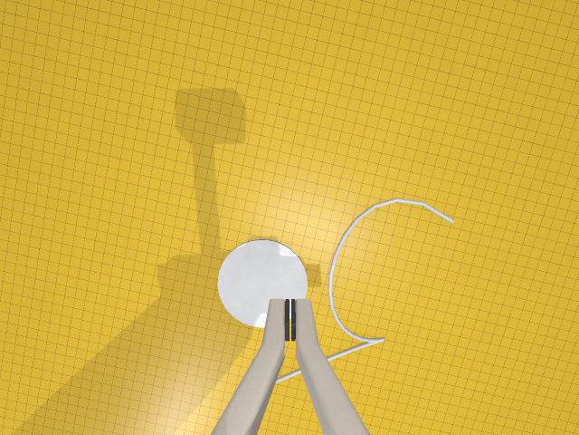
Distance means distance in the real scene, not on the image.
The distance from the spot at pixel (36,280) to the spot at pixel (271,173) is 10.8 inches.
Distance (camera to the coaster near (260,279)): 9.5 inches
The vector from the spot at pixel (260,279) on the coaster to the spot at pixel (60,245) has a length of 8.4 inches.
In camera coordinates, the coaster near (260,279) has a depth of 9.5 inches.
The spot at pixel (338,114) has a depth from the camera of 9.1 inches.
